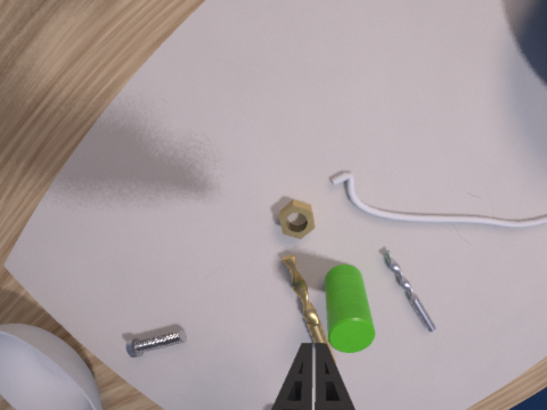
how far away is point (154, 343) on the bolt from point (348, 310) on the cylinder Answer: 157 millimetres
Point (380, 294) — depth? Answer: 240 millimetres
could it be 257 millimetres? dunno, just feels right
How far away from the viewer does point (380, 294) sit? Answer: 240 millimetres
